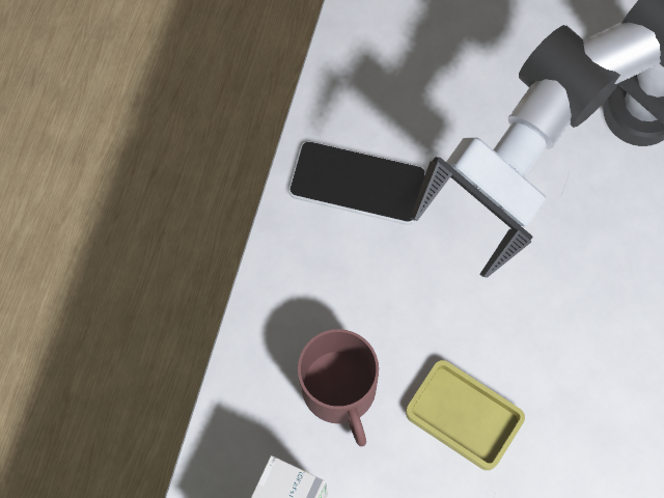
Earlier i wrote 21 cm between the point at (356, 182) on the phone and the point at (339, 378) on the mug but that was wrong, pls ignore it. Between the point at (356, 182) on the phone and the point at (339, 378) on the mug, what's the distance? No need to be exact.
24 cm
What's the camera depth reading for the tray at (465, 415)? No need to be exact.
123 cm
